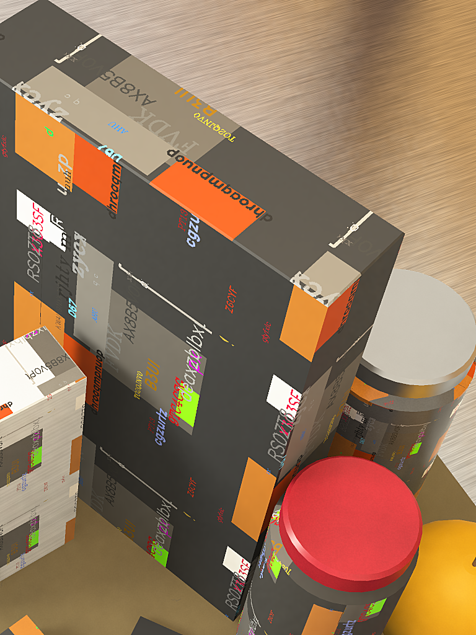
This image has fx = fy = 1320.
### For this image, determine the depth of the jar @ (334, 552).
roughly 22.9 inches

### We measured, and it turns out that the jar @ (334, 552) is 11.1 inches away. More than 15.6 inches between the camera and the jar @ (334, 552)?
no

